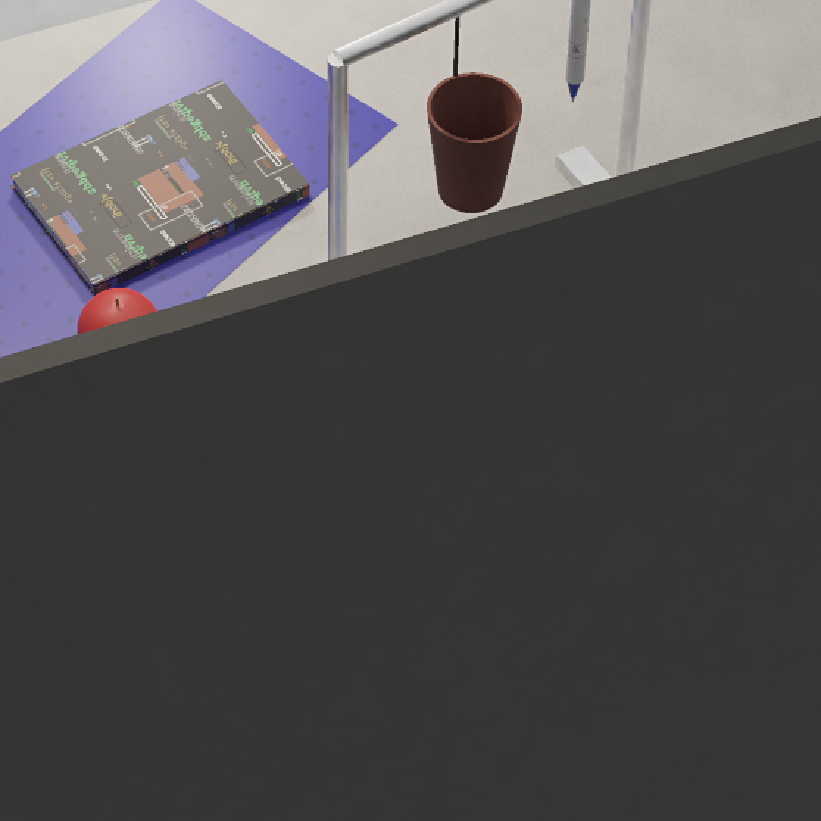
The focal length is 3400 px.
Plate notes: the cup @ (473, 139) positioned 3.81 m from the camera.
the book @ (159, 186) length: 0.3 m
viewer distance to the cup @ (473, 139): 3.81 m
